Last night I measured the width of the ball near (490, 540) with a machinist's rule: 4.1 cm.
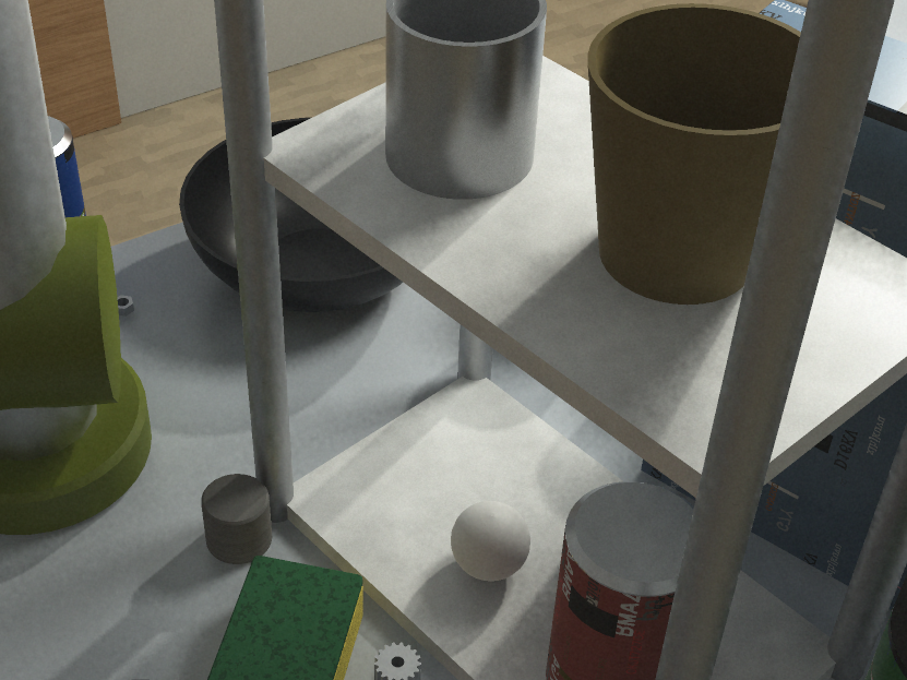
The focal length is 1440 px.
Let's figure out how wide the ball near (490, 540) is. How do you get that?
Physical size = 4.1 cm (as stated)
So the width is 4.1 cm.
